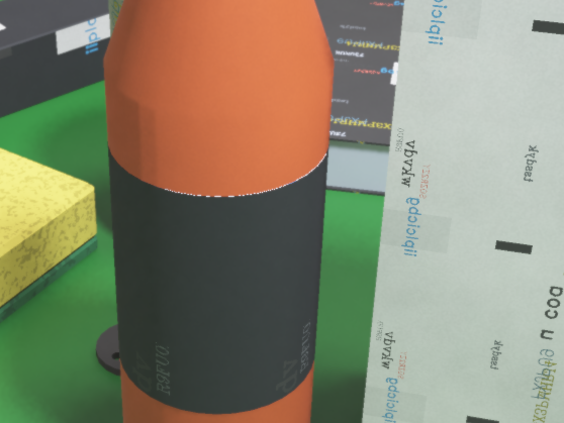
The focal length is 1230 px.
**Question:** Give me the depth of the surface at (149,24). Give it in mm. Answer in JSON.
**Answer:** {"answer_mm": 297}

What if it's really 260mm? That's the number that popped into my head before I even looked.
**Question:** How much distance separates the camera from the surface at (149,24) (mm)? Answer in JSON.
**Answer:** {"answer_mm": 297}

